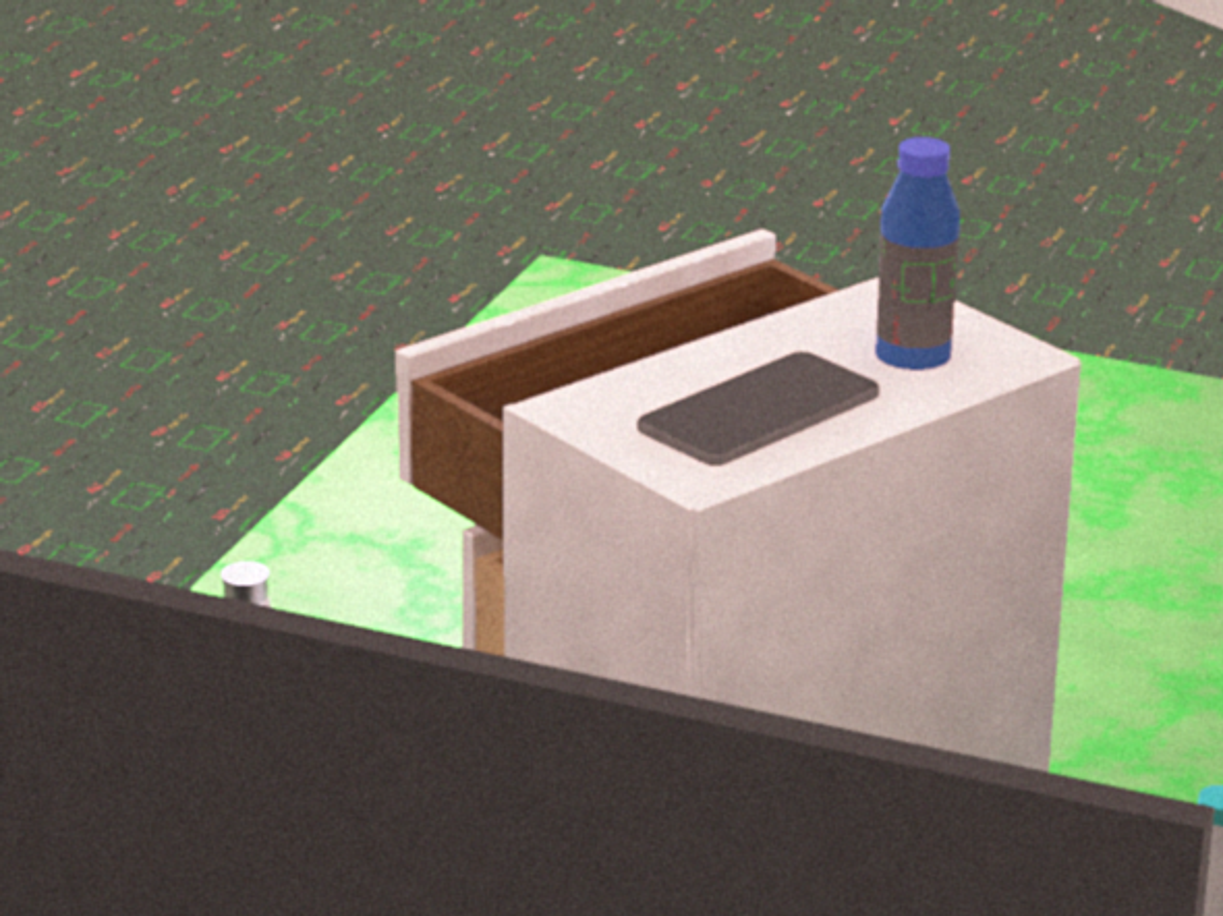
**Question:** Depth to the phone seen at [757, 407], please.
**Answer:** The depth is 7.6 ft.

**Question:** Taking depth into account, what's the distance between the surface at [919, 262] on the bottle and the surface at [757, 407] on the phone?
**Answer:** About 0.4 ft, straight-line.

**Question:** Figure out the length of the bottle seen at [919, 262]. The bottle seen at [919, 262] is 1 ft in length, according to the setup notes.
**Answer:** It's 1 ft, as stated.

